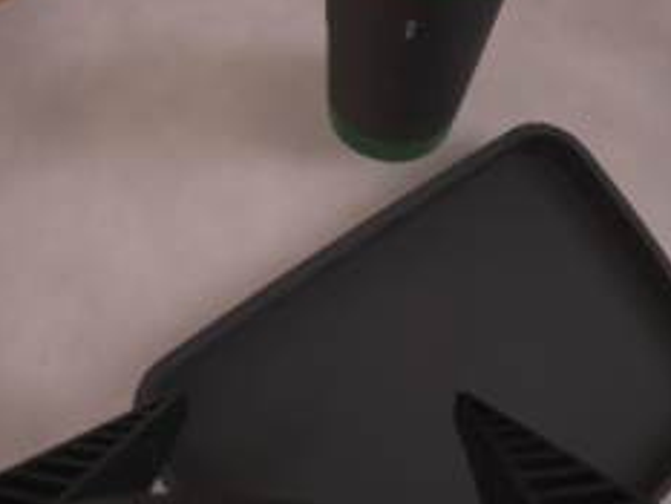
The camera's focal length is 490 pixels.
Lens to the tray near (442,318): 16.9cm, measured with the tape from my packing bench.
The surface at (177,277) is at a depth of 17.6cm.
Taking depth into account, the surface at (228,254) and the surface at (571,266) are 13.1cm apart.
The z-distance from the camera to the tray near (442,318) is 16.9cm.
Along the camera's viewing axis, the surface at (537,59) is 20.9cm out.
